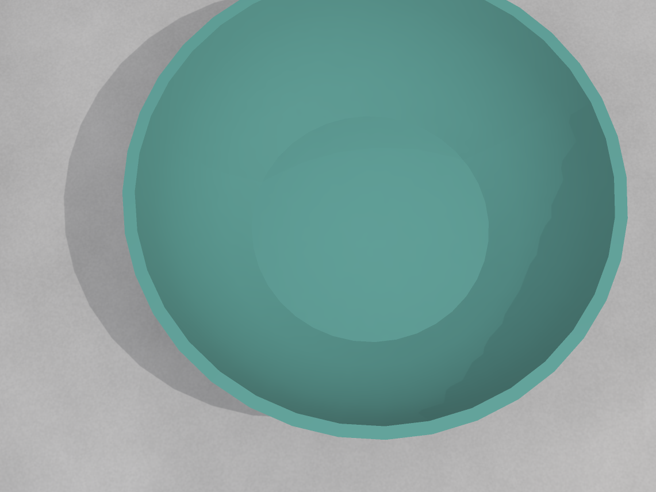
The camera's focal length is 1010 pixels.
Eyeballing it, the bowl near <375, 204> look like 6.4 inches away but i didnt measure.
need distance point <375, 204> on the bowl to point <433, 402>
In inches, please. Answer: ~2.4 inches
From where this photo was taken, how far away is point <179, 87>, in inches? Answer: ~10.1 inches
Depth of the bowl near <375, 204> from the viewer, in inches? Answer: ~10.9 inches
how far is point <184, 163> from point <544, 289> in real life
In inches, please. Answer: ~3.8 inches
